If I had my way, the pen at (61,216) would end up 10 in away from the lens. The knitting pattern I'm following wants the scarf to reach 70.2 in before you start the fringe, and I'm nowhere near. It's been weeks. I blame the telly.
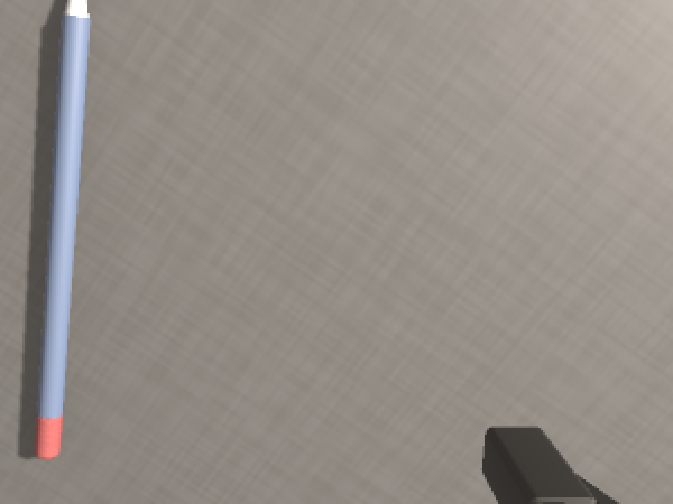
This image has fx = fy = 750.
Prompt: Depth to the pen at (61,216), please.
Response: 7.9 in.

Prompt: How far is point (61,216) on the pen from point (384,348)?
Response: 4 in.

